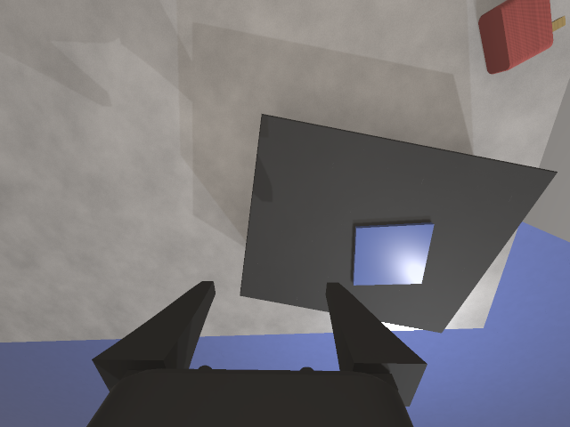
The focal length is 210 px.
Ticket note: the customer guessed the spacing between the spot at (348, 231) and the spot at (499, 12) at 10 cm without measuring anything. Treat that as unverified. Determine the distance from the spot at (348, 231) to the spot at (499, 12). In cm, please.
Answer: 19 cm.
